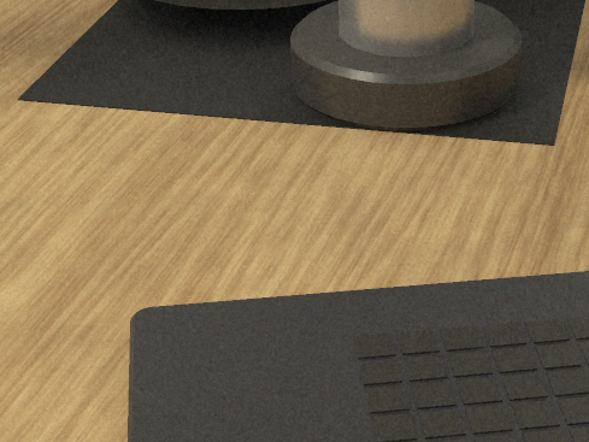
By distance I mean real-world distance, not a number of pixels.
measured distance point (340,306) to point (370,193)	13 centimetres
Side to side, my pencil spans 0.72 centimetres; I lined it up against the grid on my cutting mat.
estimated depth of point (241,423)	53 centimetres
